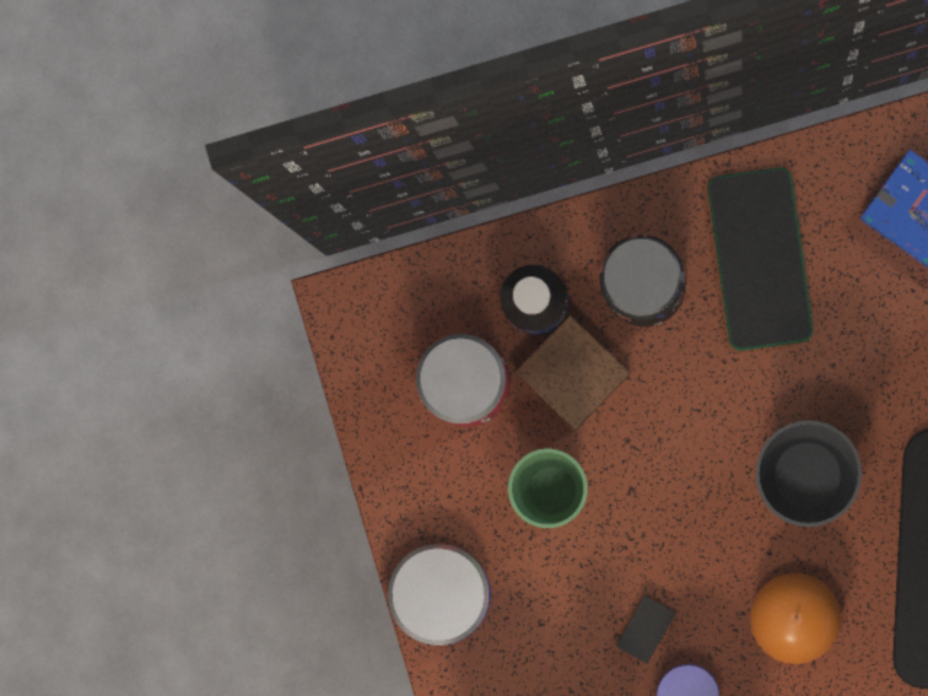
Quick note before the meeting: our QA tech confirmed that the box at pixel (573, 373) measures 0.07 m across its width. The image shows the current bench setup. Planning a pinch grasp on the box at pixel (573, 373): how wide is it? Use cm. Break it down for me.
Actual size = 7.0 cm (your figure)
Answer: 7.0 cm
